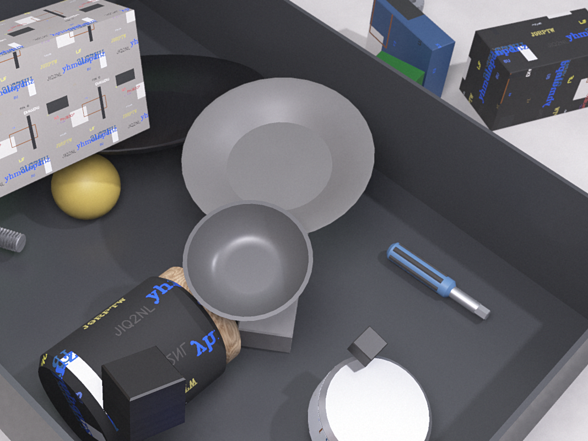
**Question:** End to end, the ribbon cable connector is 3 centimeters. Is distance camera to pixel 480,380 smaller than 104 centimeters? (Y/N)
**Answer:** Y

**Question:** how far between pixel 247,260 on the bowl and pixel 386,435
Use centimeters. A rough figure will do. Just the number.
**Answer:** 16

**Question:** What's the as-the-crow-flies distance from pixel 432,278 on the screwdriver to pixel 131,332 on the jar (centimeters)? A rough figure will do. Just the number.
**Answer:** 26

